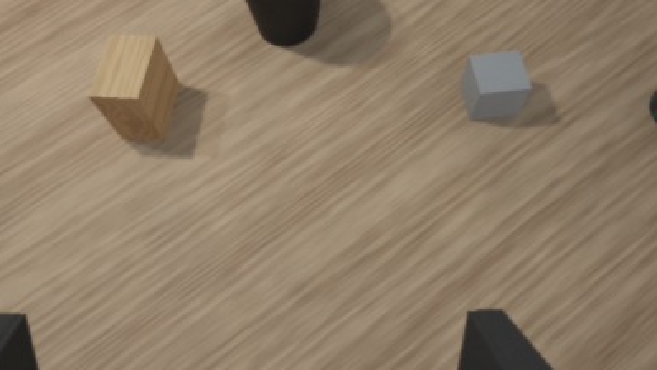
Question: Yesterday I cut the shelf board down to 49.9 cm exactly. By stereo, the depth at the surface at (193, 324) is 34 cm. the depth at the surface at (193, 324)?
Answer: 34 cm.

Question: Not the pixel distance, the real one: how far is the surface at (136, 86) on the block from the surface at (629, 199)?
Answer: 35.9 cm.

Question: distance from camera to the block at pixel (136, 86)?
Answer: 34.7 cm.

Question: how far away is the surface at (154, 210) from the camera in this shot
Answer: 37.5 cm.

